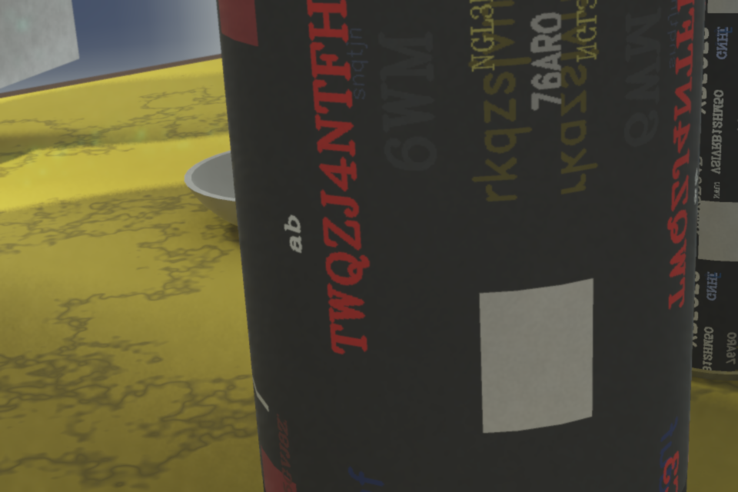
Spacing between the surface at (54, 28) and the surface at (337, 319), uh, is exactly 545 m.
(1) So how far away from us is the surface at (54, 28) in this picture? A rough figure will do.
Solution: approx. 539 cm
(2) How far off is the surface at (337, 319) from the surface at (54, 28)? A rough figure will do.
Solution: About 545 cm, going by the photo. Is 545 m a typo?
